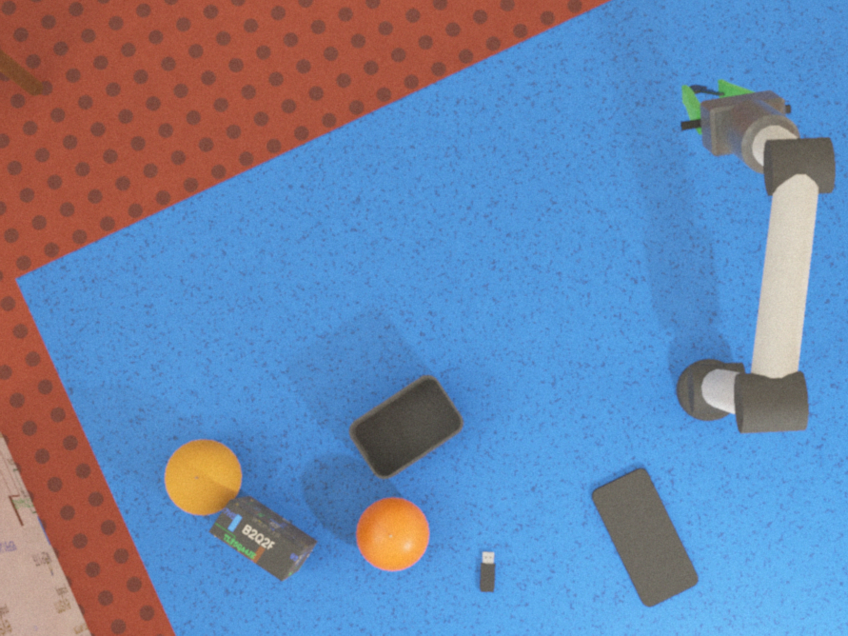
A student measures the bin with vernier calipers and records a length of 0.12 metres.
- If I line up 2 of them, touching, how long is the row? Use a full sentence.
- Going by the figure you gave, it's 0.24 metres.
